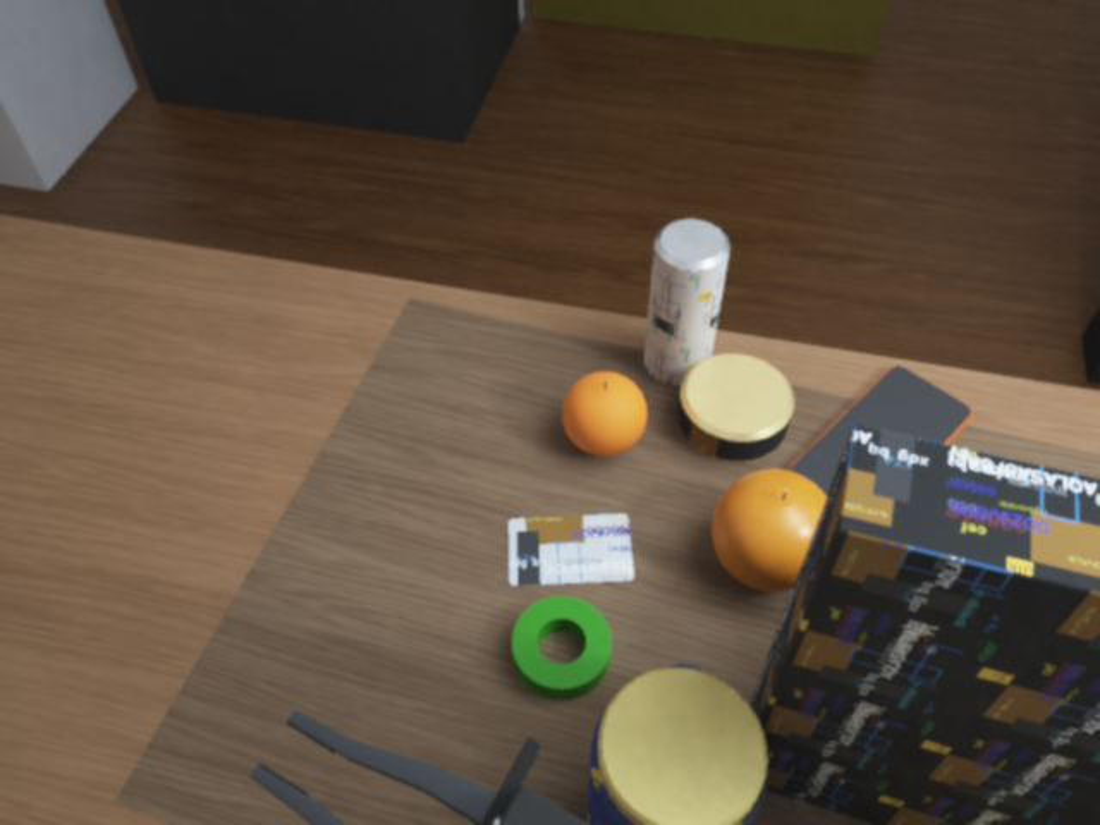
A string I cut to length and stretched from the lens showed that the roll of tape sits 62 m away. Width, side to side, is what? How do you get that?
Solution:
62 m can't be right, so I'll go by the picture.
Depth ~ 62.4 cm
Edges: (513, 648), (611, 648)
Size in the image = 611 - 513 = 98 px
Focal length ~ 970 px
Real size = depth * size in the image / focal length = 62.4 * 98 / 970 = 6.3 cm
